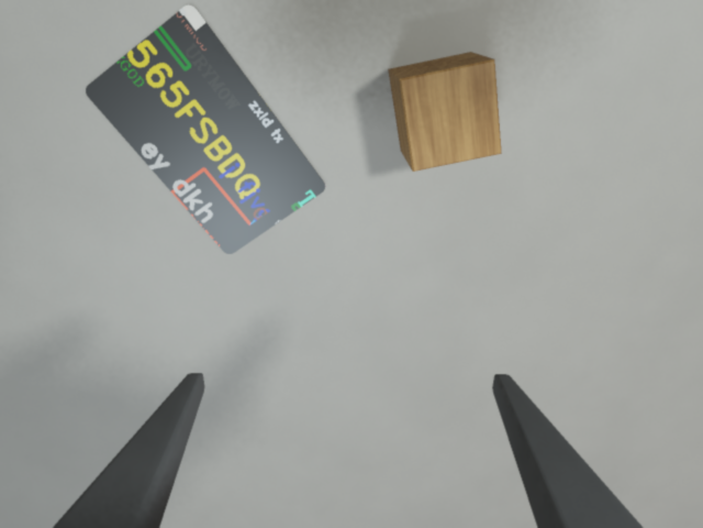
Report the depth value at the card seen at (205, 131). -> Its depth is about 0.22 m.
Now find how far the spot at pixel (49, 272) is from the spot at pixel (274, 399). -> It's about 0.119 m.
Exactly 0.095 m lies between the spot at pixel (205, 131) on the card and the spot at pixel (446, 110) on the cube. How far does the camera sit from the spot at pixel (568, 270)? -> Depth: 0.257 m.
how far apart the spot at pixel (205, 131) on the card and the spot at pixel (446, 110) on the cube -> It's 0.095 m, as stated.
